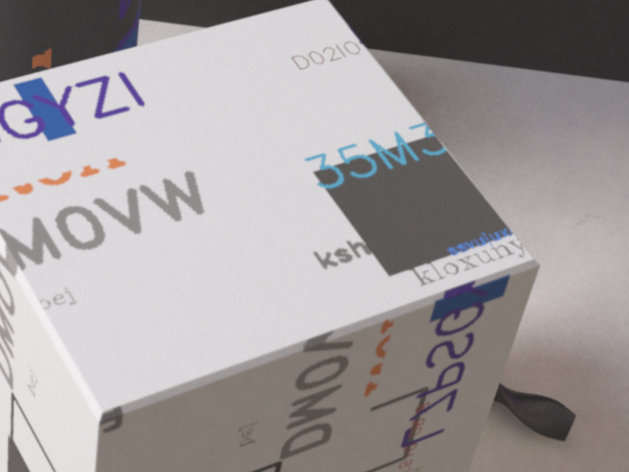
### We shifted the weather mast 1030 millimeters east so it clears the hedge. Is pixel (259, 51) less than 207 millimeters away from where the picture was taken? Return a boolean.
False

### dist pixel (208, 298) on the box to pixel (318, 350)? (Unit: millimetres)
The distance is about 16 millimeters.

